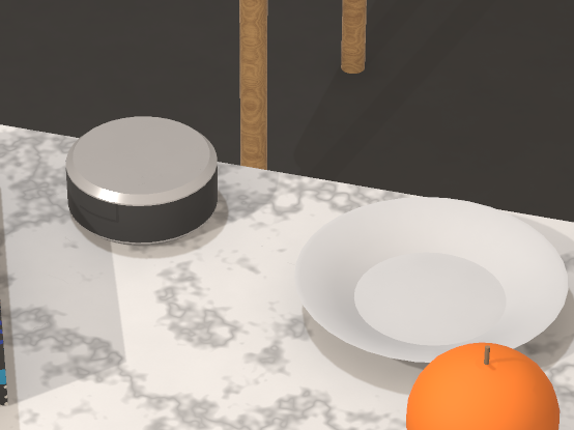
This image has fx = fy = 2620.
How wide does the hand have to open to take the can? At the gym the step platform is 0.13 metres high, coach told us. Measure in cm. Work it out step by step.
Depth ≈ 145.8 cm
Edges: (66, 180), (217, 180)
Span in the image = 217 − 66 = 151 px
True span = depth × span in the image ÷ focal length = 145.8 × 151 ÷ 2620 = 8.4 cm
